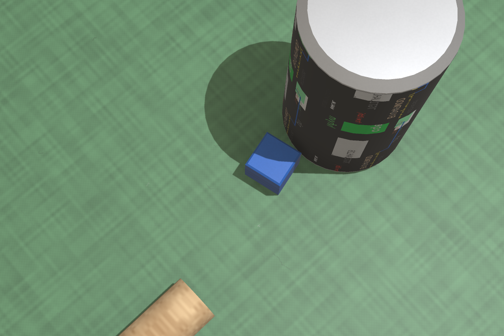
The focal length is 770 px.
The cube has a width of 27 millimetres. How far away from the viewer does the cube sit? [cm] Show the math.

True span = 2.7 cm, as given
Edge pixels: (253, 151), (291, 174)
Apparent span = sqrt((291 - 253)^2 + (174 - 151)^2) = 44 px
Distance from the camera = focal length * true span / apparent span = 770 * 2.7 / 44 = 47.2 cm
